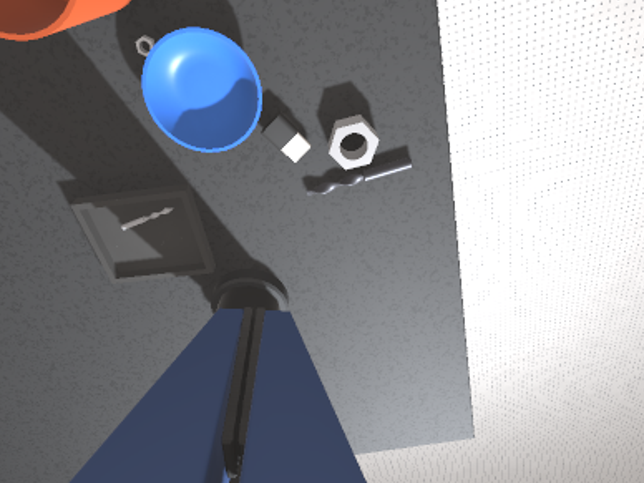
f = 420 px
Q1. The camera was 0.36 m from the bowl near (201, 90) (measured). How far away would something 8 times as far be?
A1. 2.88 m

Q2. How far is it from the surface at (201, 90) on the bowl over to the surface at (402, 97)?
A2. 0.17 m

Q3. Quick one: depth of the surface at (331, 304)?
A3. 0.51 m

